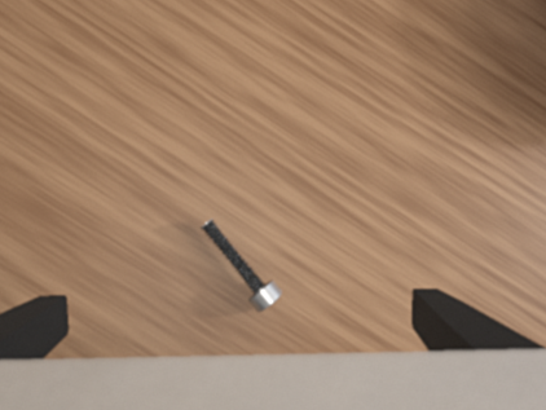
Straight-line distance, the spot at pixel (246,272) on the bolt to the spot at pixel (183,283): 2.4 centimetres.
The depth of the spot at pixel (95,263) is 17.5 centimetres.
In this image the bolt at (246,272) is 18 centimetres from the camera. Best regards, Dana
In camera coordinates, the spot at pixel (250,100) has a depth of 19.8 centimetres.
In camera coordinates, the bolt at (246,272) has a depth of 18 centimetres.
